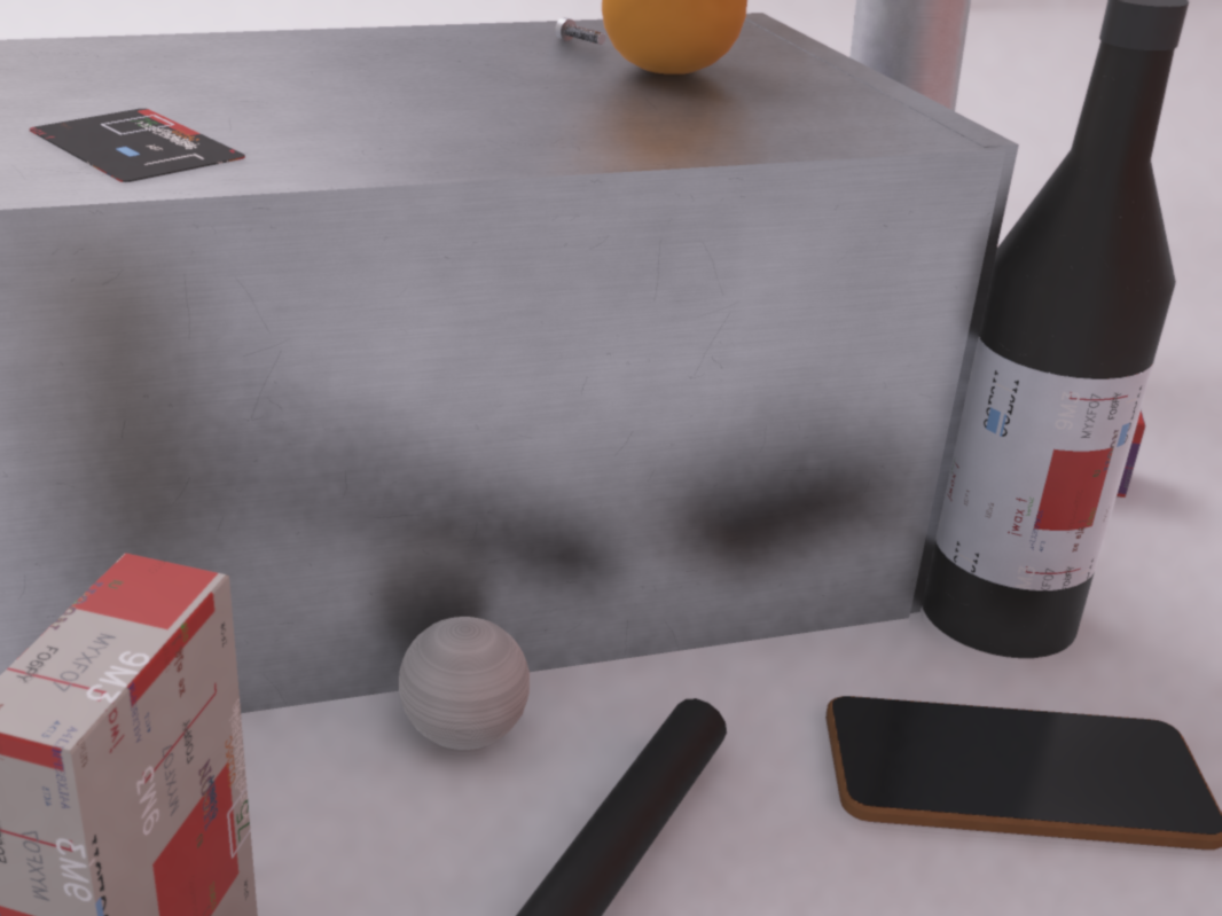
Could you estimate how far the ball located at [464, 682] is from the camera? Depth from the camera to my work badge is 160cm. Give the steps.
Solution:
Actual span ≈ 5.5 cm
Edges: (399, 683), (529, 683)
Span in pixels = 529 − 399 = 130 px
Focal length ≈ 1400 px
Distance from the camera = focal length × actual span ÷ span in pixels = 1400 × 5.5 ÷ 130 = 59.2 cm
